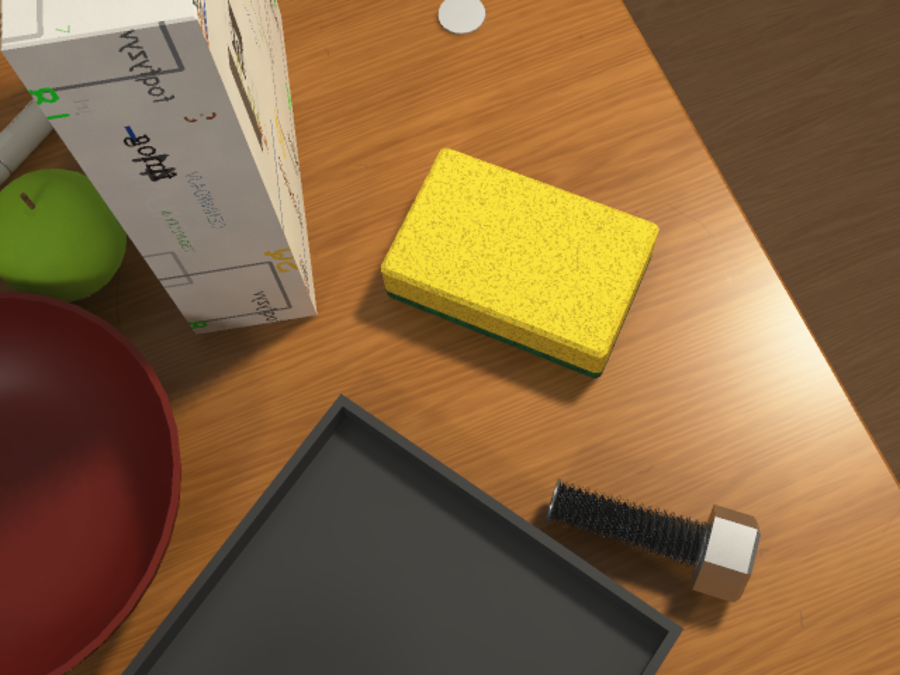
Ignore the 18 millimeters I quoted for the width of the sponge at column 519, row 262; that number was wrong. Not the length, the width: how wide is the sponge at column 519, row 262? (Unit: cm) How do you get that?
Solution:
Depth ≈ 49.7 cm
Opposite edges: (487, 334), (546, 184)
Size in pixels = √((546 - 487)² + (334 - 184)²) = 161 px
Focal length ≈ 1130 px
Physical size = depth × size in pixels / focal length = 49.7 × 161 / 1130 = 7.1 cm
